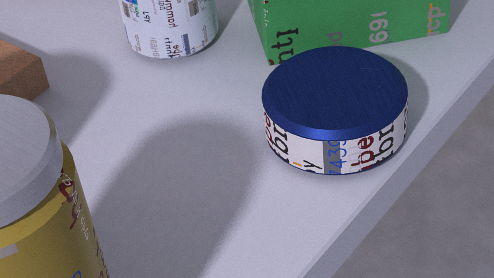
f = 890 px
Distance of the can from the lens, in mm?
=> 502mm
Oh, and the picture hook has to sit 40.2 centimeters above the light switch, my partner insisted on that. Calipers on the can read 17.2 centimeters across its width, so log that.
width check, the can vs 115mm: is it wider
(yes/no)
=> yes
